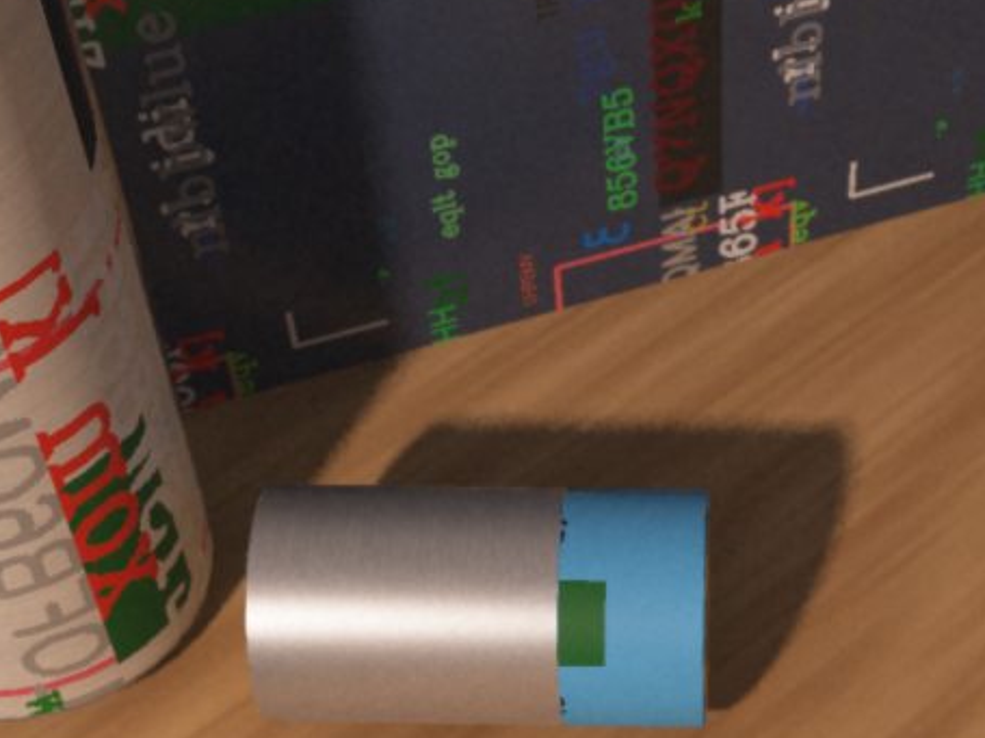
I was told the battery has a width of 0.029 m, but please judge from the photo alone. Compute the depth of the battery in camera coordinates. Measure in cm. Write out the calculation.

Actual span ≈ 3.2 cm
Edges: (475, 724), (479, 488)
Span in pixels = √((479 − 475)² + (724 − 488)²) = 236 px
Focal length ≈ 2330 px
Depth = focal length × actual span / span in pixels = 2330 × 3.2 / 236 = 31.6 cm
